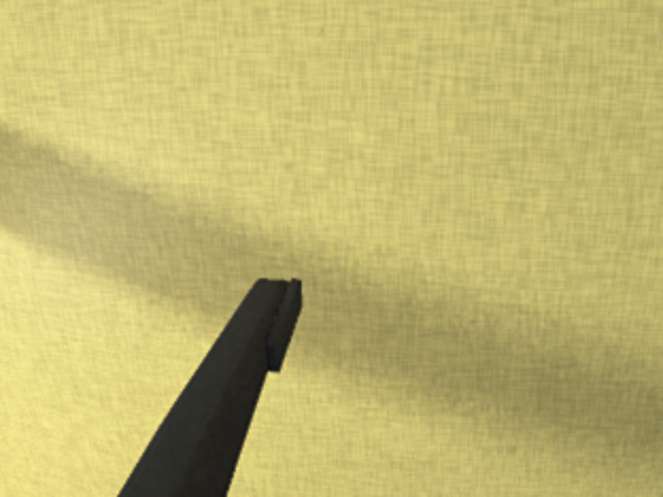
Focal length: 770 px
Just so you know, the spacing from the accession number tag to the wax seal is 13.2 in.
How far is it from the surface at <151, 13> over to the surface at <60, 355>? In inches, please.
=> approximately 8.1 in
